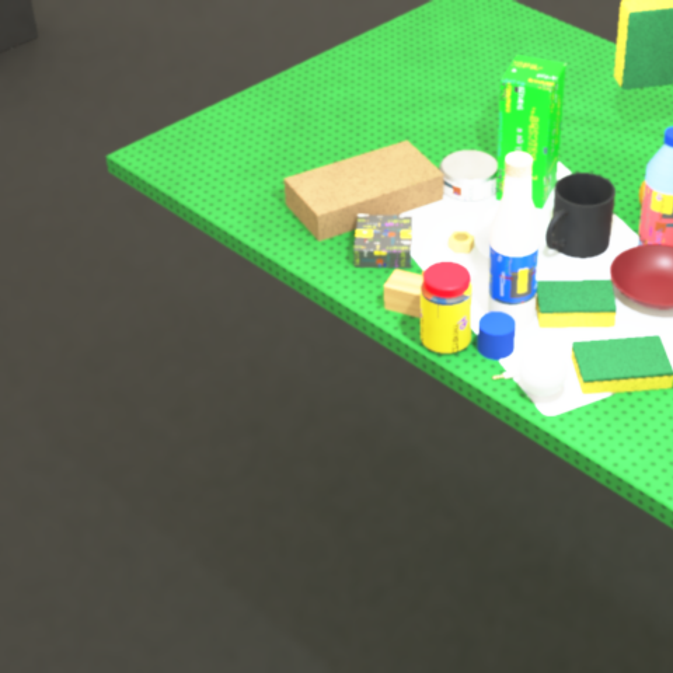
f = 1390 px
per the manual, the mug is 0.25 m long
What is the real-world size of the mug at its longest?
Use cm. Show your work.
Actual size = 25.0 cm, as given
Answer: 25.0 cm
